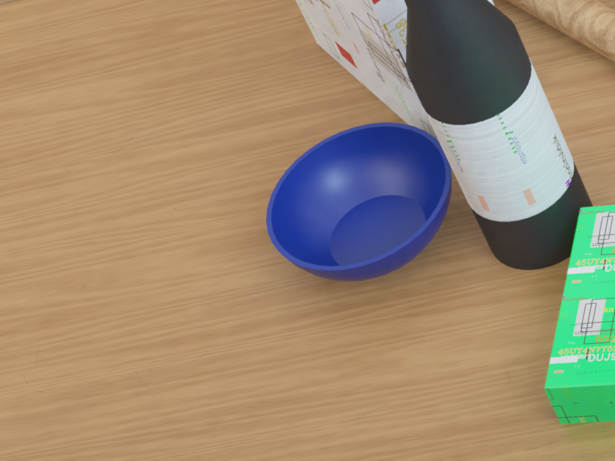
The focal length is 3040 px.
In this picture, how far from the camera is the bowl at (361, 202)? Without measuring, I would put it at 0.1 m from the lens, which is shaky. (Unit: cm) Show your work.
Actual size ~ 10.5 cm
Edge pixels: (274, 245), (448, 162)
Apparent size = sqrt((448 - 274)**2 + (245 - 162)**2) = 193 px
Distance = focal length * actual size / apparent size = 3040 * 10.5 / 193 = 165.4 cm
